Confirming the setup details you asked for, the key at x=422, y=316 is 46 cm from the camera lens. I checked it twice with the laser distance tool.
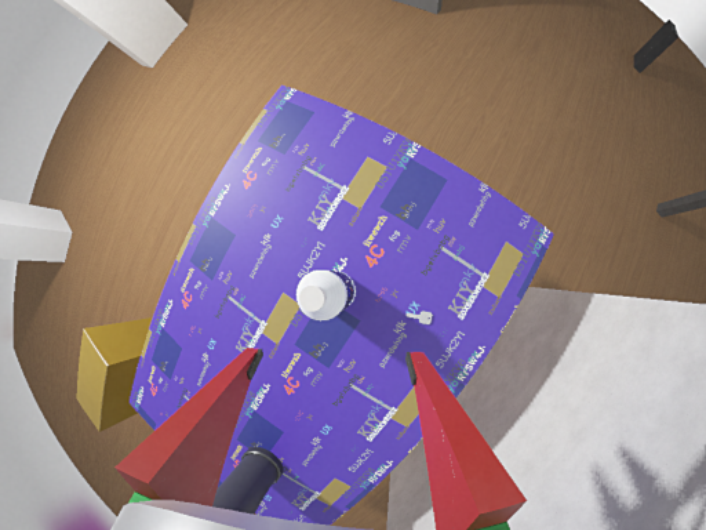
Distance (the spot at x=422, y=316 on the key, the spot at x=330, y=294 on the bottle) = 18.3 cm
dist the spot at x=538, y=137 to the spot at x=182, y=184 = 217.4 cm
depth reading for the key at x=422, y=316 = 46 cm
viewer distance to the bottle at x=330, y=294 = 36.3 cm
